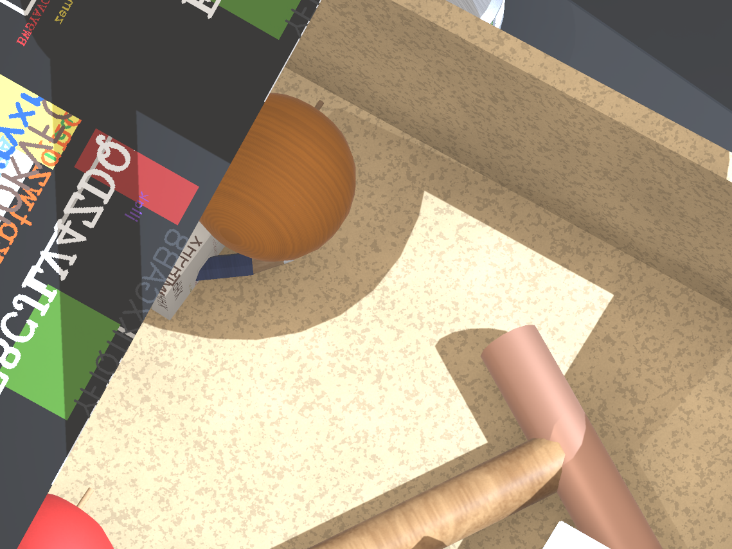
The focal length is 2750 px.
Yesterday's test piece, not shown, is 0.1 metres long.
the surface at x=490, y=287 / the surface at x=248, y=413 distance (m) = 0.12
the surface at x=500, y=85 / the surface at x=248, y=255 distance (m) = 0.13
